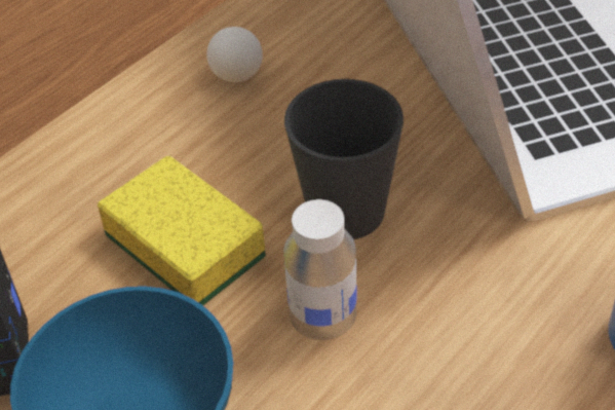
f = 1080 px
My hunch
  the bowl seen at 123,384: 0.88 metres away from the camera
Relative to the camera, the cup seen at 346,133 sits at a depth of 0.73 metres.
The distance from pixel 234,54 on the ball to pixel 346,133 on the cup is 0.13 metres.
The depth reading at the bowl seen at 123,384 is 0.66 metres.
